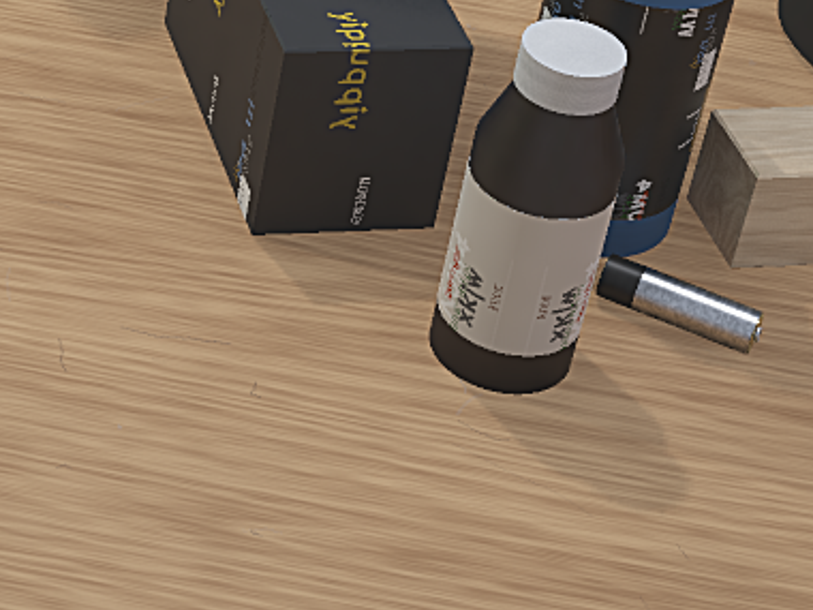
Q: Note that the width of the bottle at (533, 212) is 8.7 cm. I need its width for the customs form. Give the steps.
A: Physical size = 8.7 cm, as given
So the width is 8.7 cm.
